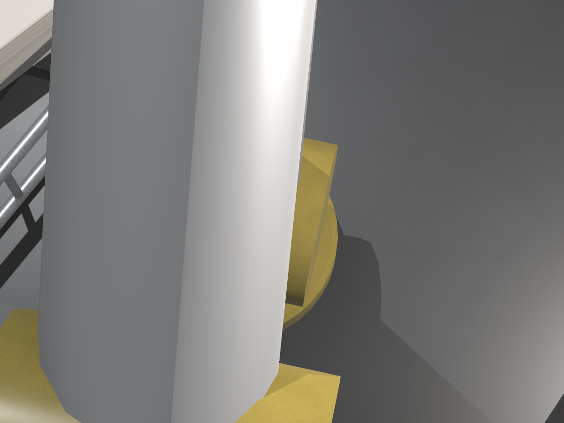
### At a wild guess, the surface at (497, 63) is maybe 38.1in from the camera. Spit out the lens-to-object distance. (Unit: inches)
44.5

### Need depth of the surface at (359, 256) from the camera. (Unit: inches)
43.1

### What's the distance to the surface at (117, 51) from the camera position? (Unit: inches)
18.1

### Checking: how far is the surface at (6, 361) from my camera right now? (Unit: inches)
20.1

